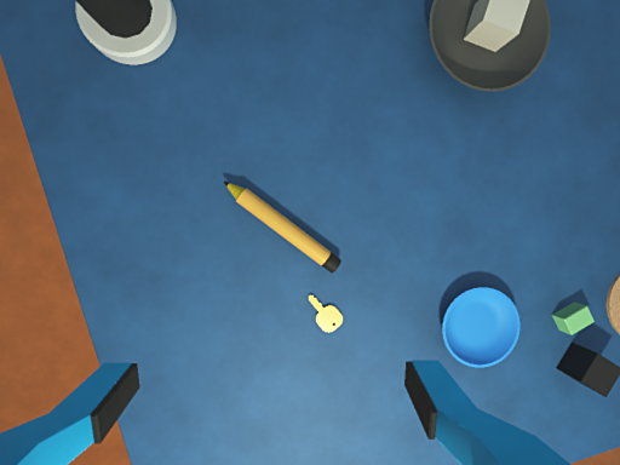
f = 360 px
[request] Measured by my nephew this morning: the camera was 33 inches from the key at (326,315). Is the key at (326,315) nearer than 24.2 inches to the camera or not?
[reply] no
